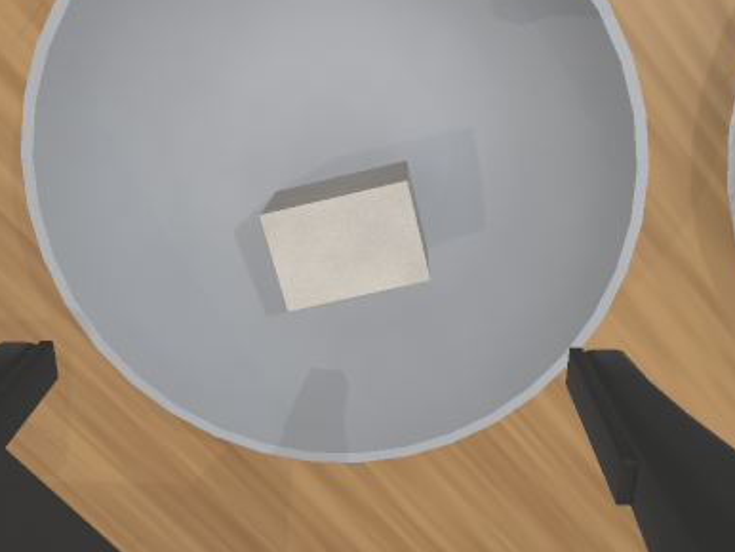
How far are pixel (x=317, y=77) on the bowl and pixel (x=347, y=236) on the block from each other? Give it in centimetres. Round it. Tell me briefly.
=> 5cm or so.
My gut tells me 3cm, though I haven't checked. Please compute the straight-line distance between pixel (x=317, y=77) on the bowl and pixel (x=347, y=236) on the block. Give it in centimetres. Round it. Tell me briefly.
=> 5cm
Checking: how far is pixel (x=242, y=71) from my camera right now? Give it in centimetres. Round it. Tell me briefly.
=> The camera is 26cm from pixel (x=242, y=71).
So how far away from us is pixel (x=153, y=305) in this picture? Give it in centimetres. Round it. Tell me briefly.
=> I'd estimate 25cm.
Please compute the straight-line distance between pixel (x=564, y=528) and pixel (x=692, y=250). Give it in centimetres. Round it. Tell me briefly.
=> My estimate is 11cm.
